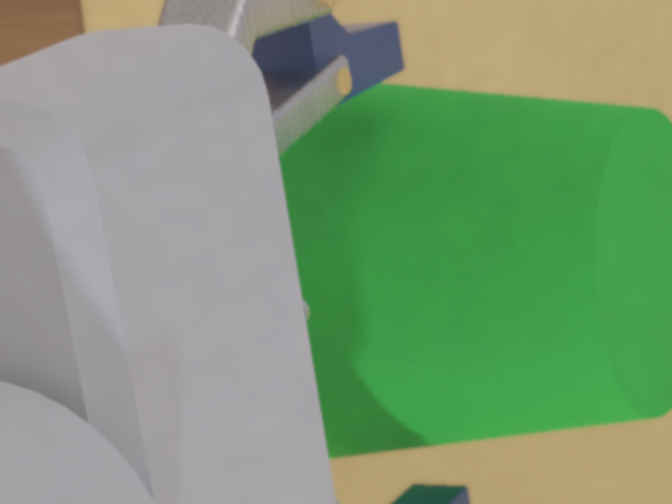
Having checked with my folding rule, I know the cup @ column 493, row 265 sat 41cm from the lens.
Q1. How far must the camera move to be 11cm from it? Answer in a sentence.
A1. That comes to 30cm.

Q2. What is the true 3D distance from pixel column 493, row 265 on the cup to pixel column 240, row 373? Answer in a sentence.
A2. The 3D distance between pixel column 493, row 265 on the cup and pixel column 240, row 373 comes to 7.7cm.

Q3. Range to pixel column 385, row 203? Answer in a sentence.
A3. Measured from the camera, pixel column 385, row 203 is 41.9cm away.

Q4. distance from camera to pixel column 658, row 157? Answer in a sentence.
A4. The z-distance from the camera to pixel column 658, row 157 is 43.1cm.

